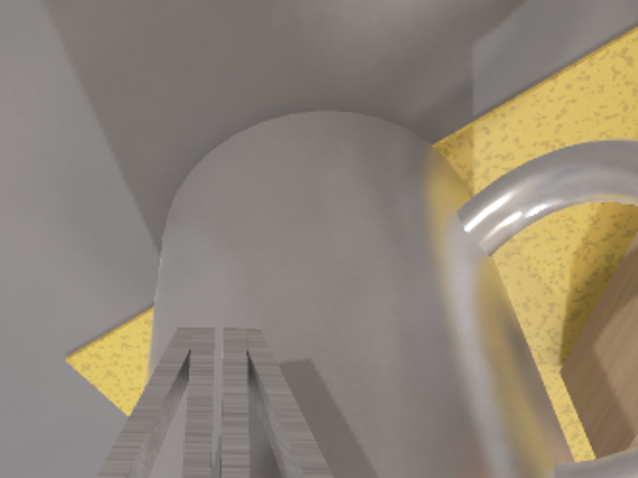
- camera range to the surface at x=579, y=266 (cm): 19.4
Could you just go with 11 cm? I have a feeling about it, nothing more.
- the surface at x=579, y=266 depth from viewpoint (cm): 19.4
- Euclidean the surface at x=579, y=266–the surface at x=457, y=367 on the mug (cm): 9
